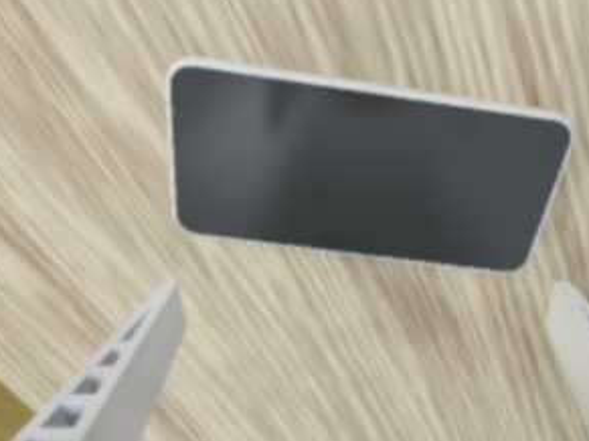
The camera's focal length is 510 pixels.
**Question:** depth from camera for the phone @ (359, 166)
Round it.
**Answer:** About 21 cm.

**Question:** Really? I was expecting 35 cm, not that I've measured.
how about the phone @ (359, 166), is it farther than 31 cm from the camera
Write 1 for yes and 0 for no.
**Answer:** 0

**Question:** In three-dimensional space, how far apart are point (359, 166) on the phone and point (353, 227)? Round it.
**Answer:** Just about 3 cm.

